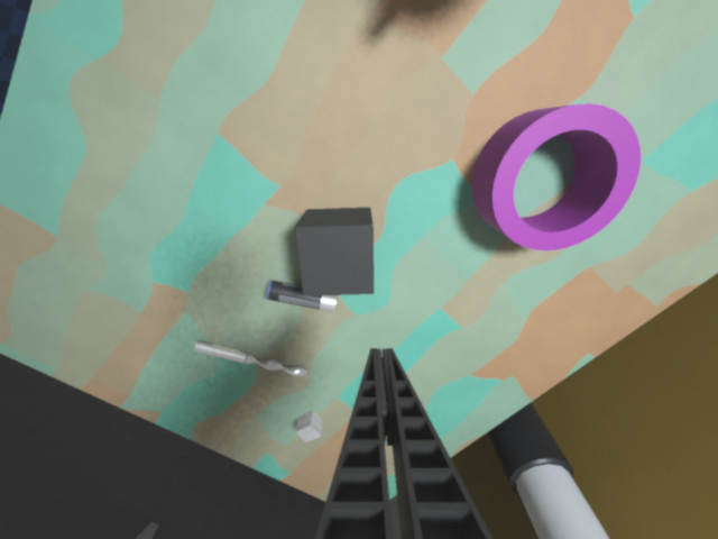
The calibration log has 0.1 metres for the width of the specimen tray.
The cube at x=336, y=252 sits 0.24 metres from the camera.
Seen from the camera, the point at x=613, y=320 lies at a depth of 0.34 metres.
